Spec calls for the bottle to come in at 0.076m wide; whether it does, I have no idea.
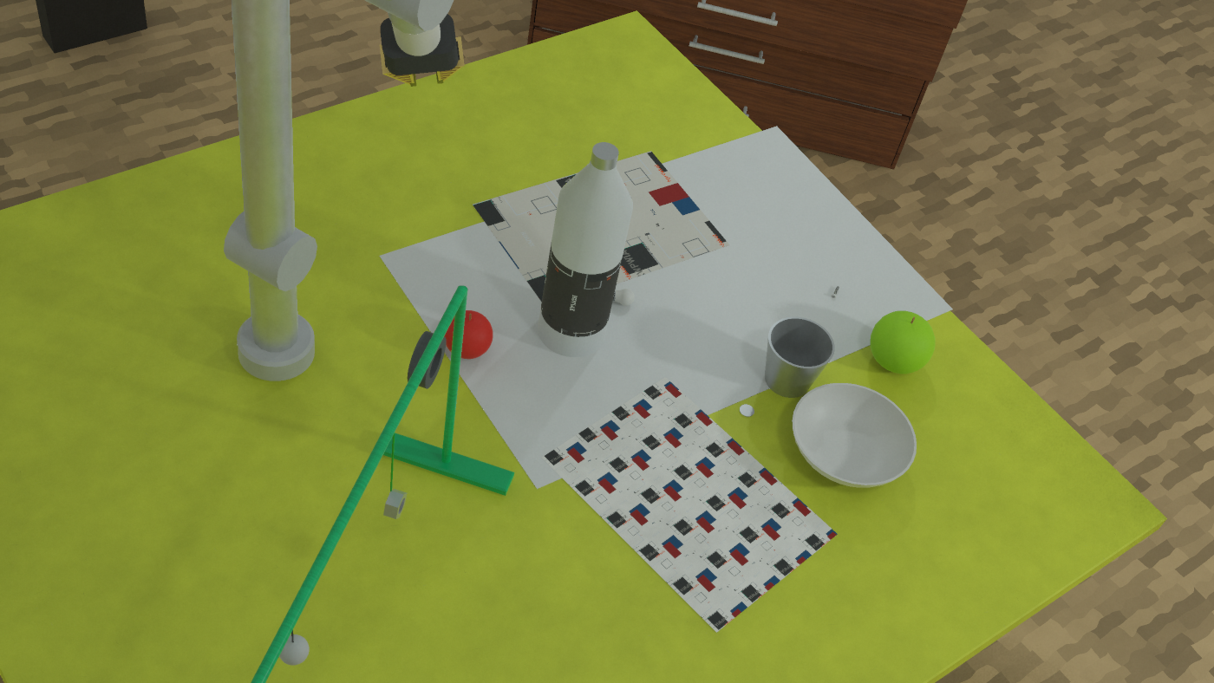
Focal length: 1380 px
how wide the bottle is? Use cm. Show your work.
Distance from the camera ≈ 163.5 cm
Endpoints: (551, 242), (622, 257)
Size in pixels = sqrt((622 - 551)^2 + (257 - 242)^2) = 73 px
Actual size = distance from the camera * size in pixels / focal length = 163.5 * 73 / 1380 = 8.6 cm
